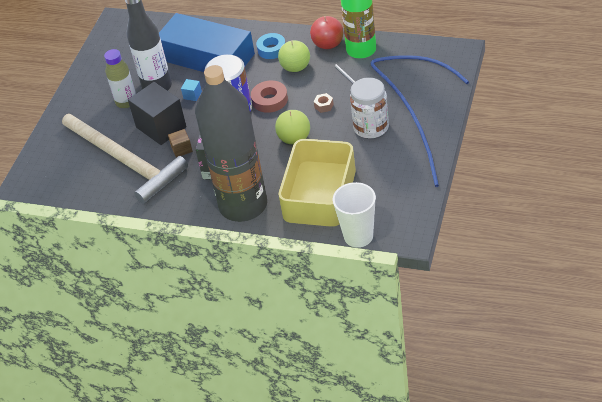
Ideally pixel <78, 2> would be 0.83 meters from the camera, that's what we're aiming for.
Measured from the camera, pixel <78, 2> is 3.93 meters away.
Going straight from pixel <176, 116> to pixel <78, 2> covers 1.88 meters.
